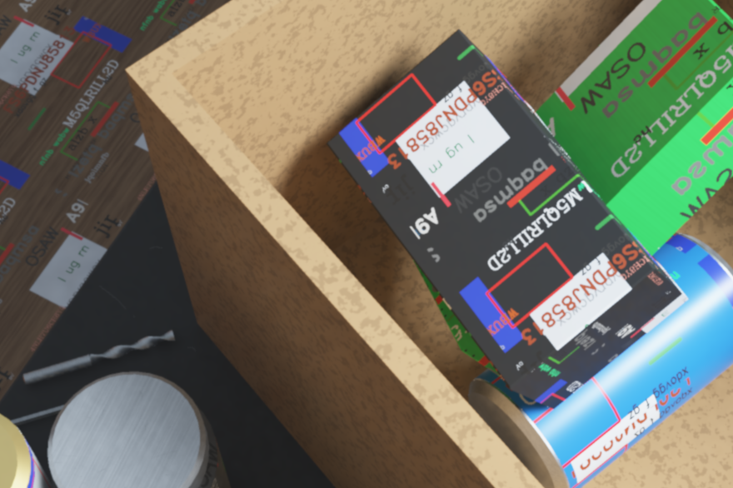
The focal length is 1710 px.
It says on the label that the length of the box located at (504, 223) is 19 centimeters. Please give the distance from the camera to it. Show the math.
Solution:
Real span ≈ 19.0 cm (as stated)
Edges: (389, 88), (612, 360)
Apparent span = √((612 − 389)² + (360 − 88)²) = 352 px
Distance = focal length × real span / apparent span = 1710 × 19.0 / 352 = 92.3 cm
